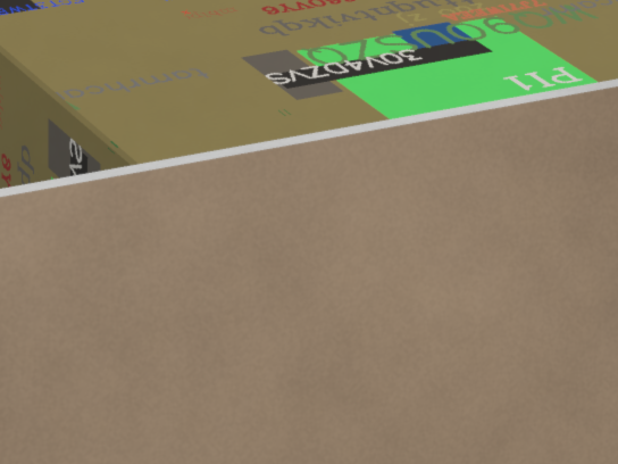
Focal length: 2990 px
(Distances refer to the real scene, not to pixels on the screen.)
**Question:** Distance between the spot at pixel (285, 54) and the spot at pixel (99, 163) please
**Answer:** 5.7 centimetres

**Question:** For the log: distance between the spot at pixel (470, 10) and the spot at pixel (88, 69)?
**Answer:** 8.9 centimetres

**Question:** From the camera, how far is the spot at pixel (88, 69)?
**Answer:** 60.1 centimetres

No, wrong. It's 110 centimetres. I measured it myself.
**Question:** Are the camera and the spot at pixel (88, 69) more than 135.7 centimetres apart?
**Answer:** no

